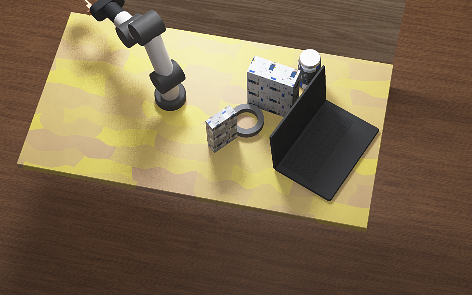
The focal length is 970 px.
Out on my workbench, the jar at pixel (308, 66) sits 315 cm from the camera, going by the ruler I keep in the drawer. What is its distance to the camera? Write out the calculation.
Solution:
Distance from the camera = 315.0 cm (given)
No estimate is needed, so the answer is 315.0 cm.
